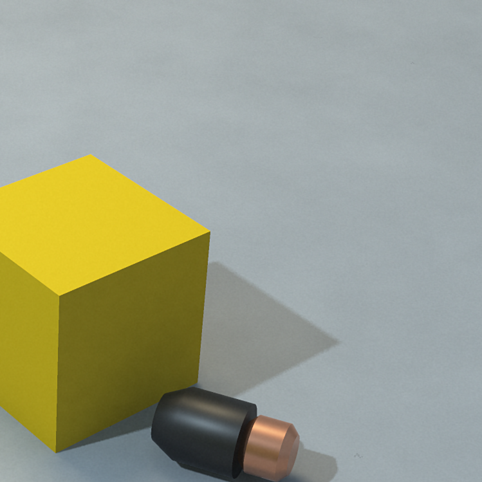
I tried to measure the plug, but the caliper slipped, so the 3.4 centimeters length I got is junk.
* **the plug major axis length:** 4 centimeters
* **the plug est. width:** 2.1 centimeters
